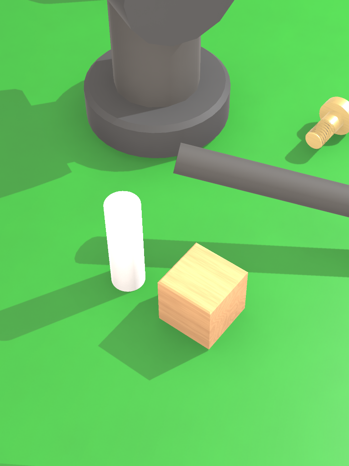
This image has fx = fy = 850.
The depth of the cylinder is 22 inches.
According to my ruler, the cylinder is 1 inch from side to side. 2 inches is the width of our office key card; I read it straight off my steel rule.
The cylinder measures 1 inch across.
